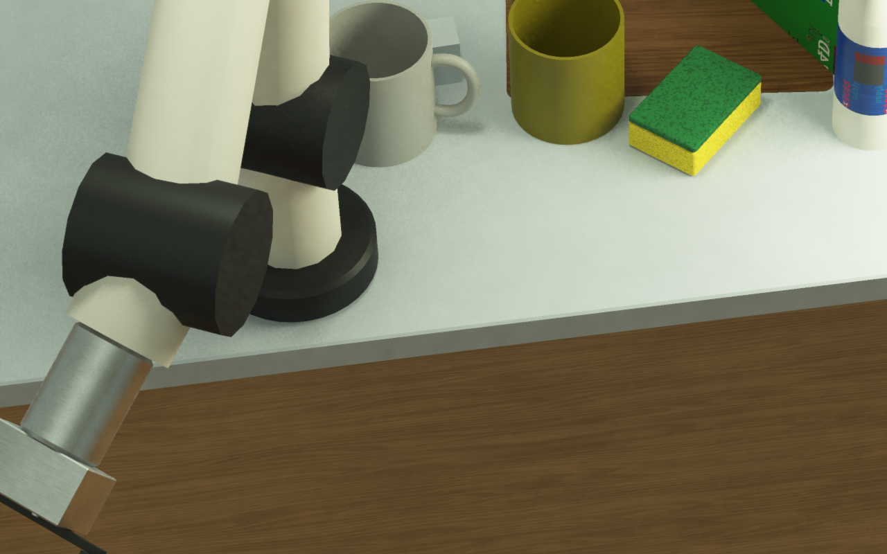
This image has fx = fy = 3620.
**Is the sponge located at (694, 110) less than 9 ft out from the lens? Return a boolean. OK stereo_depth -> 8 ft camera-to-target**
true

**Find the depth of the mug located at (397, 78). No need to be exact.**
8 ft

